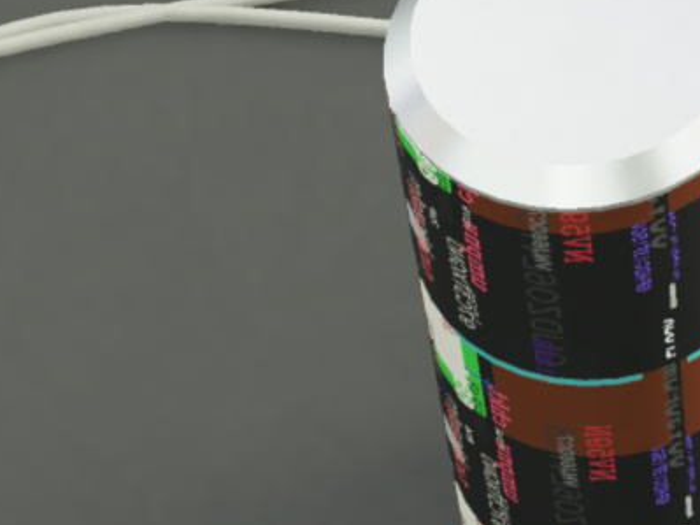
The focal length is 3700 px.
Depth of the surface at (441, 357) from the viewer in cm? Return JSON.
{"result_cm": 54.5}
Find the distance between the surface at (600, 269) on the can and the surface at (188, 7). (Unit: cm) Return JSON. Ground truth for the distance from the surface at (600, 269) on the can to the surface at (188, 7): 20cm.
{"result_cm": 20}
